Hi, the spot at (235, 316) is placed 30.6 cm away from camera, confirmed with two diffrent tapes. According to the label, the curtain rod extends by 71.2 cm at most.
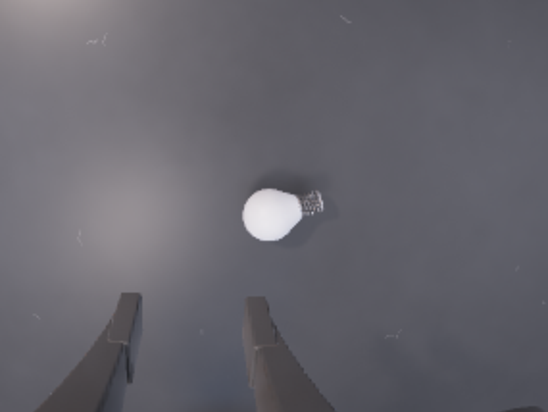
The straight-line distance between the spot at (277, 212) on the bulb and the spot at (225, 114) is 6.6 cm.
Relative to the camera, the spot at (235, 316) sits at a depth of 30.6 cm.
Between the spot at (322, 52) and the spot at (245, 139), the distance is 7 cm.
